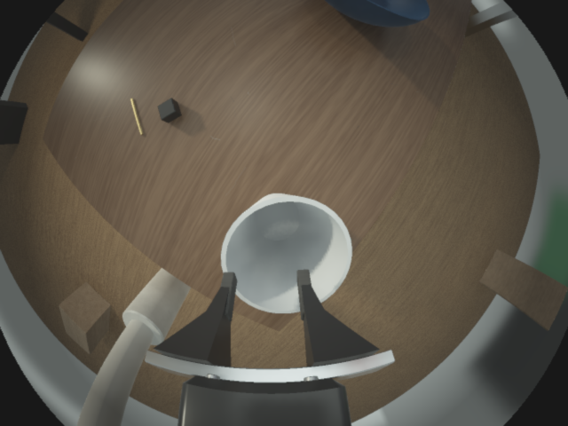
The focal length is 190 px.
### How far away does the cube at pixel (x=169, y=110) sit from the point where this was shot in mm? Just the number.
163

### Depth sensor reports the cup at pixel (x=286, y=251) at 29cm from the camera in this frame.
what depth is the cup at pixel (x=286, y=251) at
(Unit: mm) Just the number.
290

